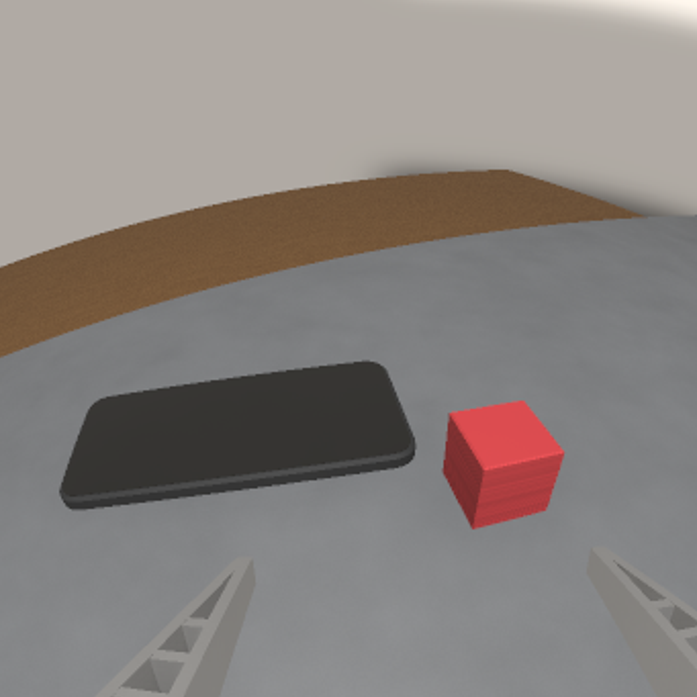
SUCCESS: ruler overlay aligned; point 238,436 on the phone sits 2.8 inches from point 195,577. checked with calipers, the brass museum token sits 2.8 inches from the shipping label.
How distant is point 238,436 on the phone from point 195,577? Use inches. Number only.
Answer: 2.8
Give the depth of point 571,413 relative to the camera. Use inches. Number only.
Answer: 9.5
